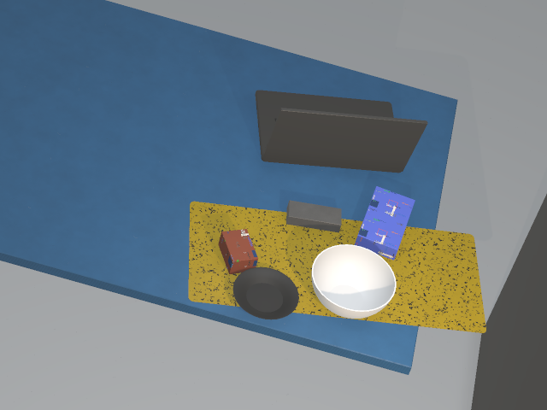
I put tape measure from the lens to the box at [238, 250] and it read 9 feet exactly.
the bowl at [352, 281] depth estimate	9 feet
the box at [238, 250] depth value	9 feet
